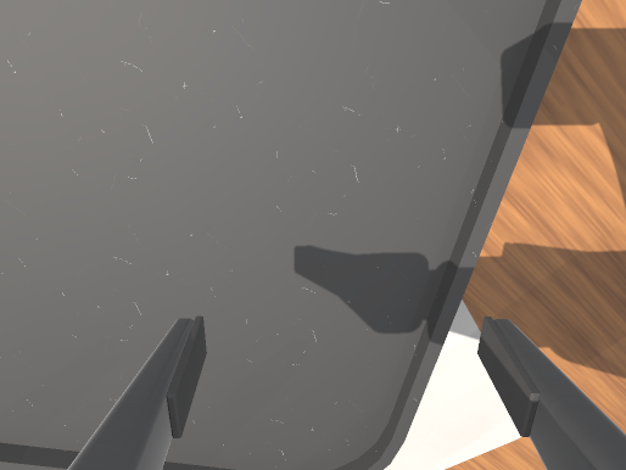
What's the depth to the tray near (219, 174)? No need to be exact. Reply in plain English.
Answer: It's roughly 15 centimetres from the lens.
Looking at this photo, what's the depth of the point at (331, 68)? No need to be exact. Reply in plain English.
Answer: Somewhere near 14 centimetres.
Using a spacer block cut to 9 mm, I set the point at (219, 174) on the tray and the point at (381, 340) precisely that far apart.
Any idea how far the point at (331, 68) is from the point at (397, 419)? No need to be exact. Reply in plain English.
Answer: The distance is about 15 centimetres.
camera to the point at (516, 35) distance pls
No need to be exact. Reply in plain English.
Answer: Close to 14 centimetres.
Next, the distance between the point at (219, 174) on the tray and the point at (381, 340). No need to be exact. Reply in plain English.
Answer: It looks closer to 9 centimetres, so I'd double-check that 9 mm.
